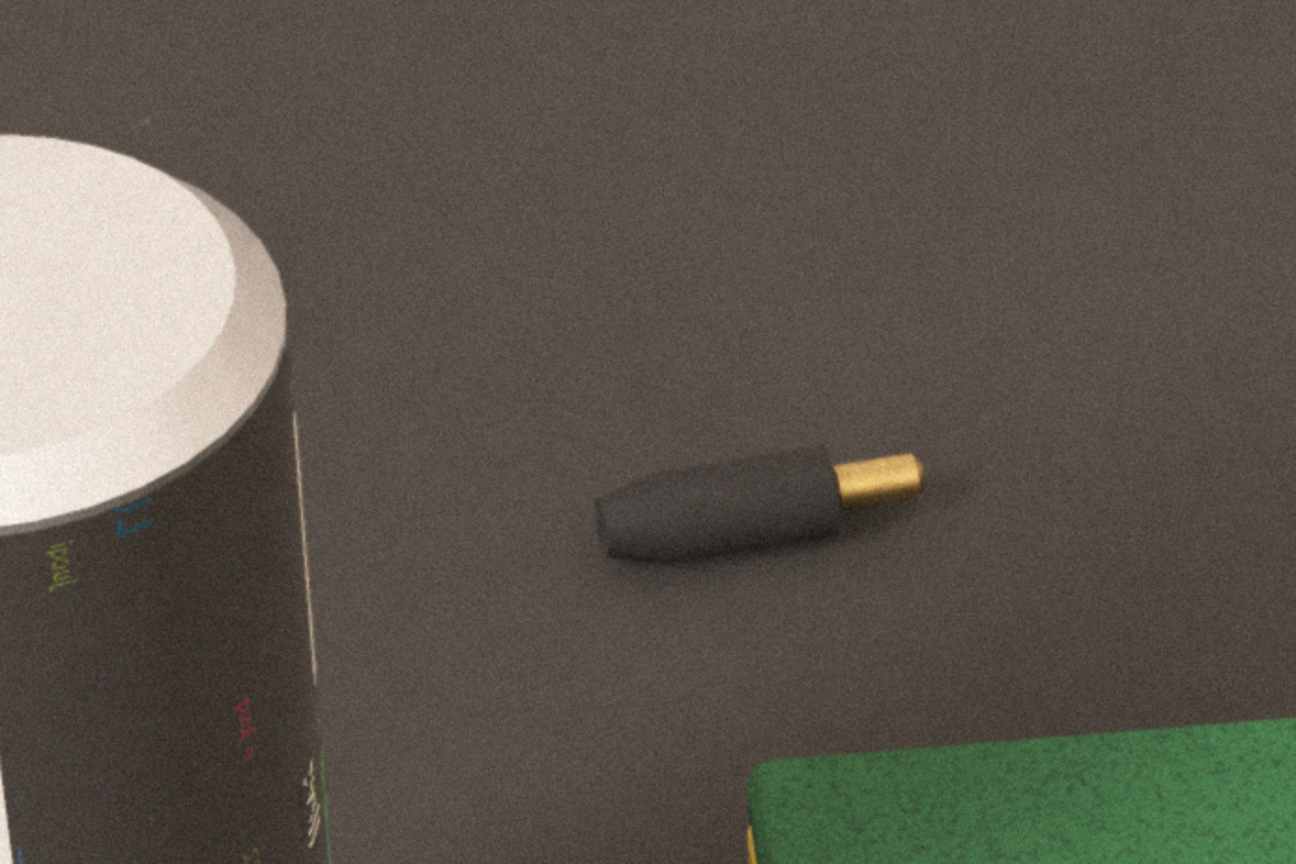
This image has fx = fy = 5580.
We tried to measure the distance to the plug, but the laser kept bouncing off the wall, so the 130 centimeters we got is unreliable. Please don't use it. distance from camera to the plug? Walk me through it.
Real size ≈ 3.9 cm
Endpoints: (597, 528), (922, 475)
Size in the image = √((922 - 597)² + (528 - 475)²) = 329 px
Distance = focal length · real size / size in the image = 5580 · 3.9 / 329 = 66.1 cm
